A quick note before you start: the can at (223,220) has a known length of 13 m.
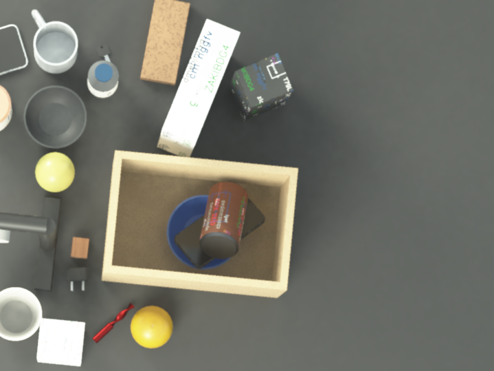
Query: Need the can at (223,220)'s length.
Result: It looks closer to 13 centimeters, so I'd double-check that 13 m.
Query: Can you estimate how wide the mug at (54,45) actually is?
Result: 7 centimeters
